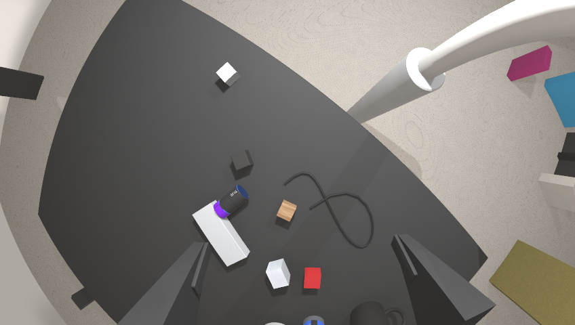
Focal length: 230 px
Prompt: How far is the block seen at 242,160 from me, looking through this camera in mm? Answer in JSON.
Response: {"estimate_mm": 385}

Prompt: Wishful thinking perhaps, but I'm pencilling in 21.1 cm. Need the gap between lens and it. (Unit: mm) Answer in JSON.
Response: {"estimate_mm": 385}

